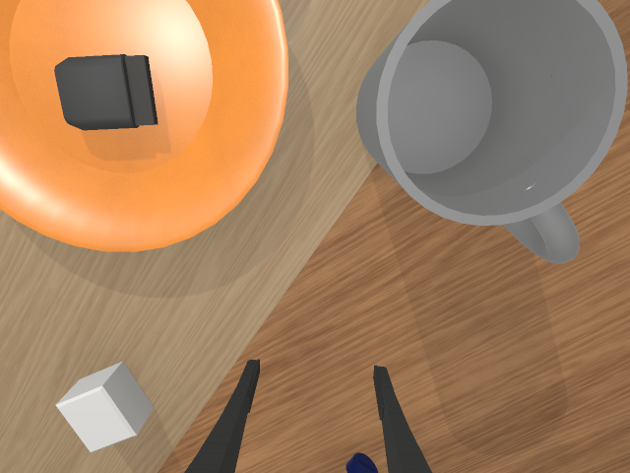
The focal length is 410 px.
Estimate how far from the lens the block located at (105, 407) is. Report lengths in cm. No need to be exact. About 22 cm
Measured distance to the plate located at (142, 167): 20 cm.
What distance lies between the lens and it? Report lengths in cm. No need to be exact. 20 cm
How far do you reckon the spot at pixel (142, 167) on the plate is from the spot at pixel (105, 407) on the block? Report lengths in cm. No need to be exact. About 13 cm
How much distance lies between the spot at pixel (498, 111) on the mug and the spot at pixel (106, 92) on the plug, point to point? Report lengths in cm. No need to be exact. About 17 cm
